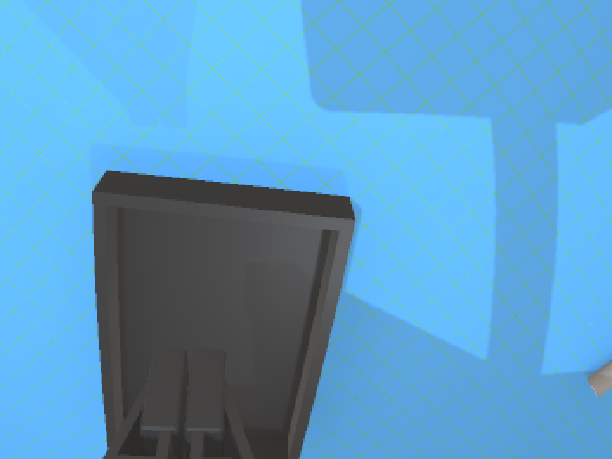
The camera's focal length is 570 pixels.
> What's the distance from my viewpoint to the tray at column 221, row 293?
19.7 cm
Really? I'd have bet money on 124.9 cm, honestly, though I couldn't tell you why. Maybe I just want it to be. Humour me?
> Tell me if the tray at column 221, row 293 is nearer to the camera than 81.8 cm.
Yes
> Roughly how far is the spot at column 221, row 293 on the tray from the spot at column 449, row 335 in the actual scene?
9 cm
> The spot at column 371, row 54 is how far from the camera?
16.3 cm
